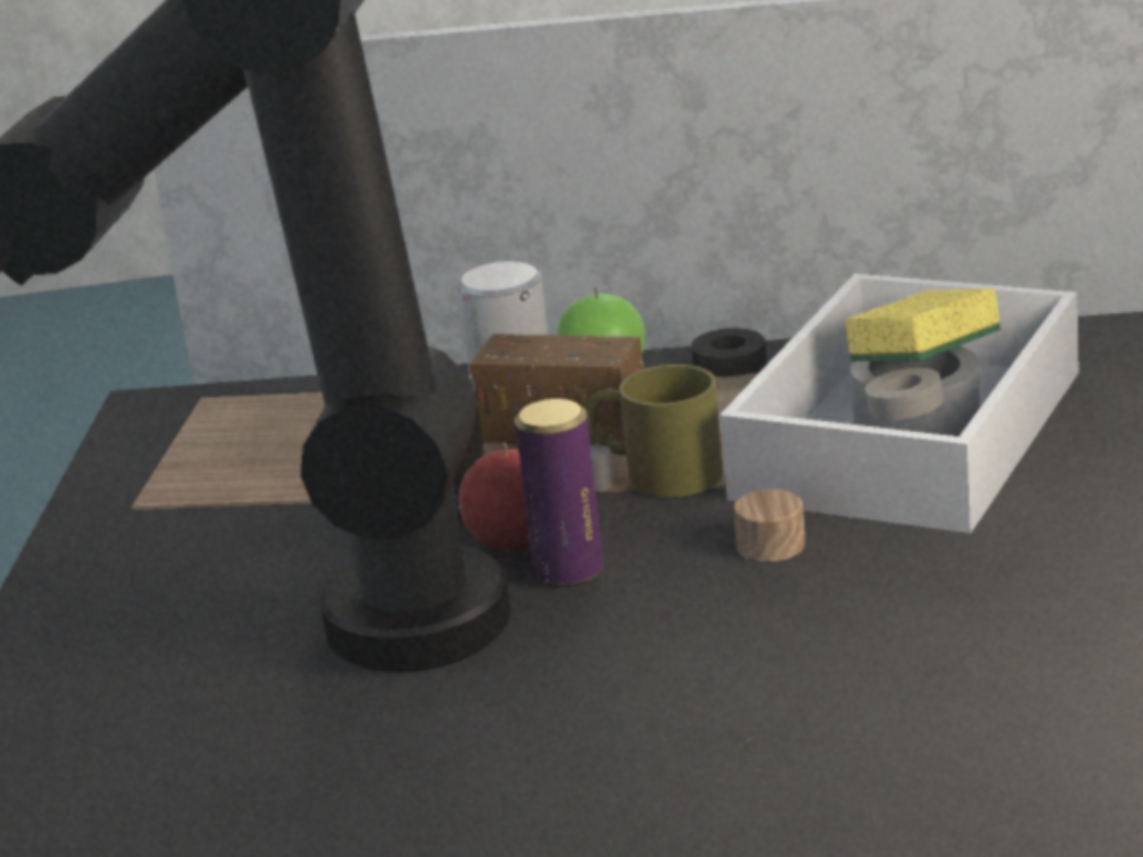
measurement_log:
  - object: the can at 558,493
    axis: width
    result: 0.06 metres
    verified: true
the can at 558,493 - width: 0.06 metres
